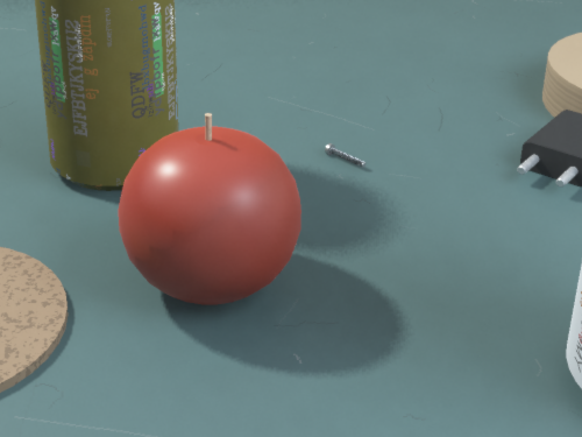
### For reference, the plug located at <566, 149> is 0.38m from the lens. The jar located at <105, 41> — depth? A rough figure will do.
0.34m

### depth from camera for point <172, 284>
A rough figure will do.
0.29m

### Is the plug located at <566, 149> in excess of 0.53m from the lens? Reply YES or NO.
NO

